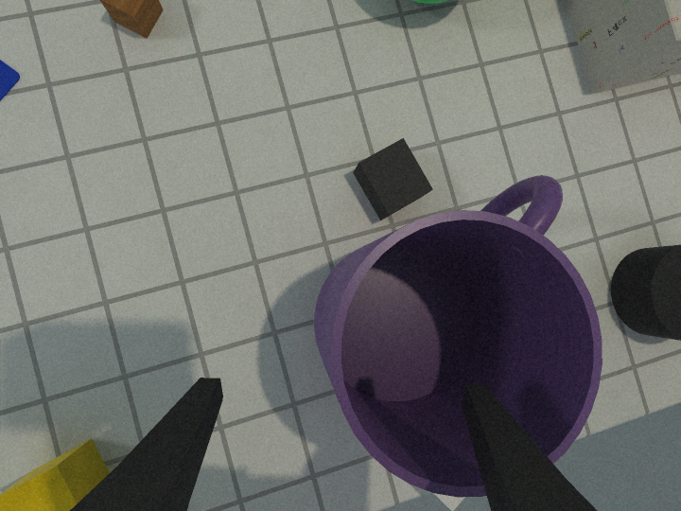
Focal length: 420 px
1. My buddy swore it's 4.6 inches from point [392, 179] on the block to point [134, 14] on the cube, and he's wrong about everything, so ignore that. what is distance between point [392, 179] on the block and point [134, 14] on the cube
5.7 inches
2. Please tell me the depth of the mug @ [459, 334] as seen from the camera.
8.7 inches
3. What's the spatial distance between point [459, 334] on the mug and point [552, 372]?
2.8 inches
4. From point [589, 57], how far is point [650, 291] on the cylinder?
5.3 inches
